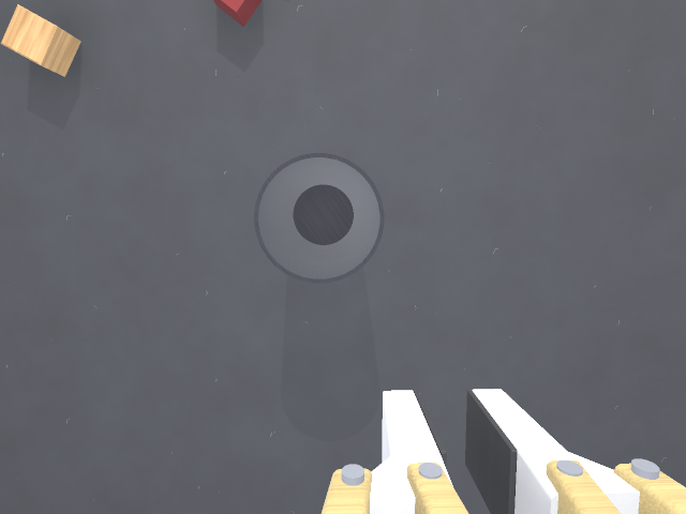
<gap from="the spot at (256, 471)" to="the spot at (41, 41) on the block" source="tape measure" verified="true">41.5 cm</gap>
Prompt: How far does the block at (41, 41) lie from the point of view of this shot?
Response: The depth of the block at (41, 41) is 32.8 cm.

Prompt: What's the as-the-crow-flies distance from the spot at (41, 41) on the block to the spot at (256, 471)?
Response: The distance from the spot at (41, 41) on the block to the spot at (256, 471) is 41.5 cm.

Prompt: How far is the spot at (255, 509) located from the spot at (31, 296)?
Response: The vector from the spot at (255, 509) to the spot at (31, 296) has a length of 29.3 cm.

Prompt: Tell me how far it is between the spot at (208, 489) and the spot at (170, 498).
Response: The vector from the spot at (208, 489) to the spot at (170, 498) has a length of 3.8 cm.

